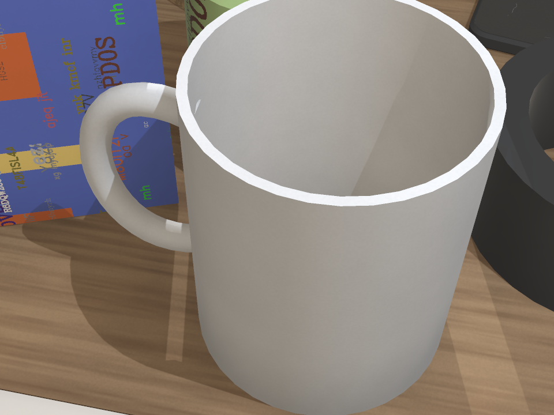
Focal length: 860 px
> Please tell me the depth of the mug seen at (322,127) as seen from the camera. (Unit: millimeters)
294 millimetres or so.
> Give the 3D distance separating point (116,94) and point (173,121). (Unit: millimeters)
I'd say 18 millimetres.
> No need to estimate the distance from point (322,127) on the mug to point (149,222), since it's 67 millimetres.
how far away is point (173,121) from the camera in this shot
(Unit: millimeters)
The camera is 244 millimetres from point (173,121).
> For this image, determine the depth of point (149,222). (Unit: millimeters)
The depth is 288 millimetres.
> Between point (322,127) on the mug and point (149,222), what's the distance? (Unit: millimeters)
No need to estimate: it's 67 millimetres.
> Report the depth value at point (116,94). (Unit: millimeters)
The depth is 245 millimetres.
